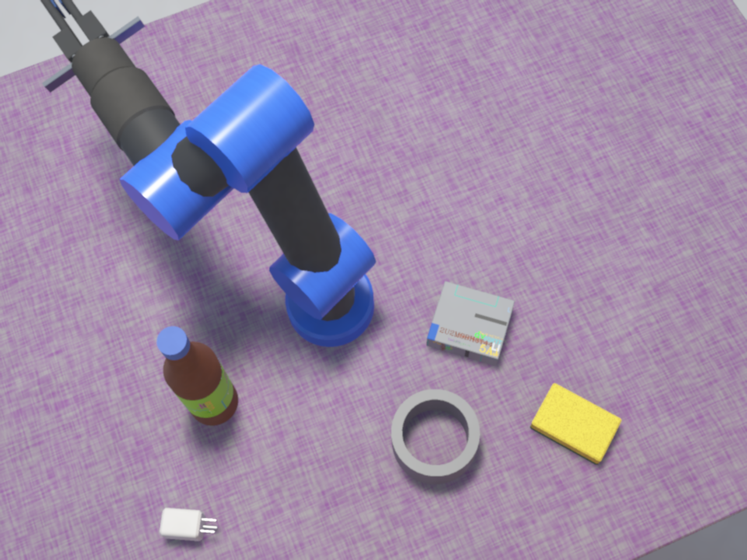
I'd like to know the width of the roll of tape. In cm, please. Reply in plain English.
Edge to edge, the roll of tape spans 9.9 cm.

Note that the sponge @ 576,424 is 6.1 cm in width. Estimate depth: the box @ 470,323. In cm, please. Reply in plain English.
The box @ 470,323 has a depth from the camera of 121 cm.

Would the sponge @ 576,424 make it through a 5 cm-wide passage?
No

